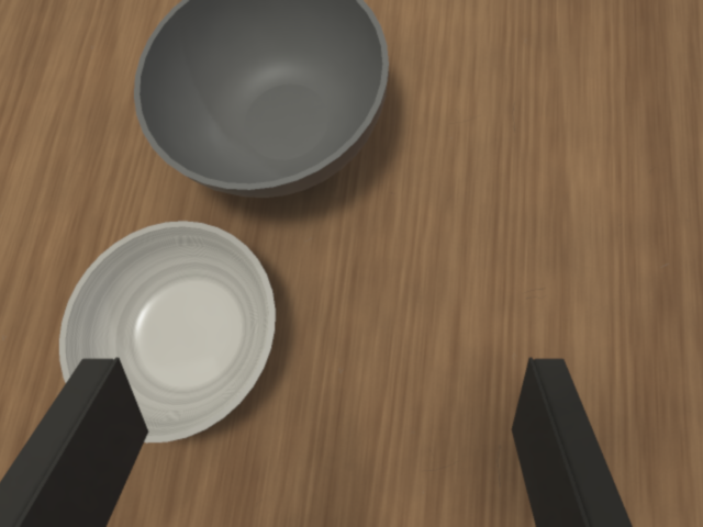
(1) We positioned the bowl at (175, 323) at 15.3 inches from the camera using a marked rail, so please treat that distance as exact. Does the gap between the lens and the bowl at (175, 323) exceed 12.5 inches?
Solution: yes
